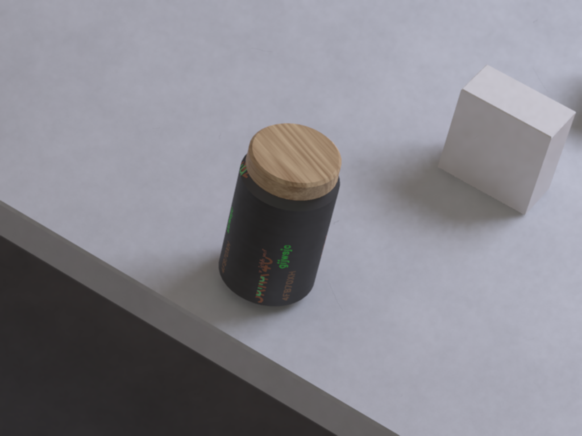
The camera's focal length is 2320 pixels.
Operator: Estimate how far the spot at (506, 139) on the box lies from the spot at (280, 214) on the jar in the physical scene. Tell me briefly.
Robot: Close to 0.22 meters.
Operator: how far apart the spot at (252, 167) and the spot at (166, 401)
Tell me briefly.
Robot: Roughly 0.89 meters.
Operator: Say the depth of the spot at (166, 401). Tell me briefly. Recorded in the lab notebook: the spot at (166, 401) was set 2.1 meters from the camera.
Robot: That's 2.1 meters.
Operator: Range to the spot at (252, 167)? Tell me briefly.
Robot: 1.32 meters from the camera.
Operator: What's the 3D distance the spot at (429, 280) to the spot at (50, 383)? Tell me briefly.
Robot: It comes to 0.75 meters.
